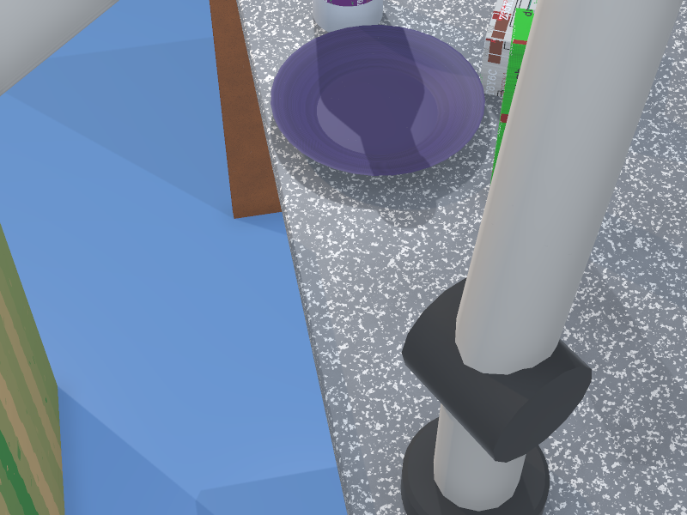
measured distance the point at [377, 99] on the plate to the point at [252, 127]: 84 cm
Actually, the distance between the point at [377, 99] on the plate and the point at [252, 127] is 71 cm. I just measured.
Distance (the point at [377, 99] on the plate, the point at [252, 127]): 71 cm
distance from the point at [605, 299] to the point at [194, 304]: 96 cm
